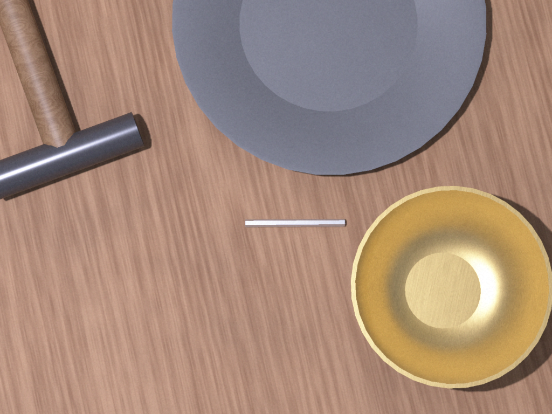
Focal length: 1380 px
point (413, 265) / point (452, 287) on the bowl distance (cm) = 3.1
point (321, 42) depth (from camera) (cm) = 100.7
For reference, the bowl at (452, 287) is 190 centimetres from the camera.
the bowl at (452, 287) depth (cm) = 190
